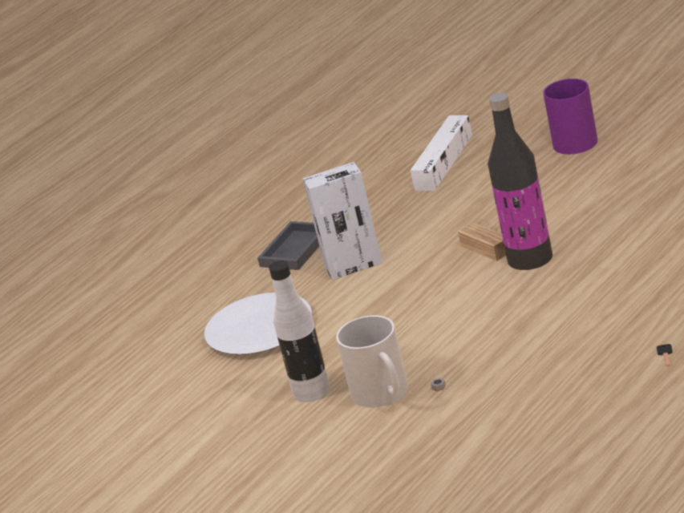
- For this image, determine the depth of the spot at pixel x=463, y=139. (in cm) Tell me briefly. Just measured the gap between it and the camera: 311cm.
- 311cm, going by the figure you gave.
